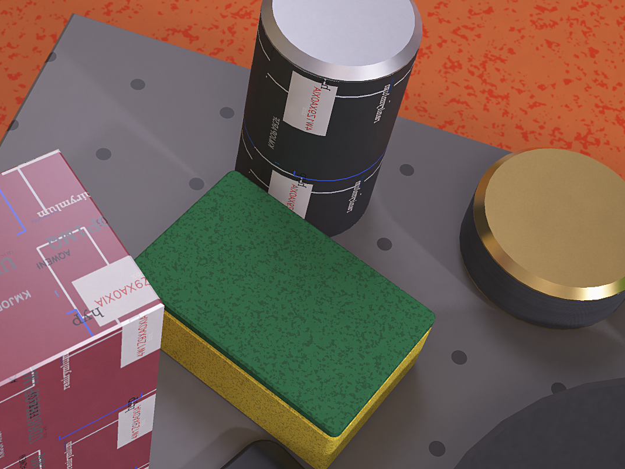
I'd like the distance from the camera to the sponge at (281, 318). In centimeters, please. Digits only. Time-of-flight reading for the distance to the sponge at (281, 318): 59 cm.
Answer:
59
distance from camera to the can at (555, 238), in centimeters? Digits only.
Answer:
64.9
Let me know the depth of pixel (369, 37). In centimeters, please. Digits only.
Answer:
56.9
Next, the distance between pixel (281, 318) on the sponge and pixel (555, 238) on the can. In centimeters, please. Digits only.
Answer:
15.8
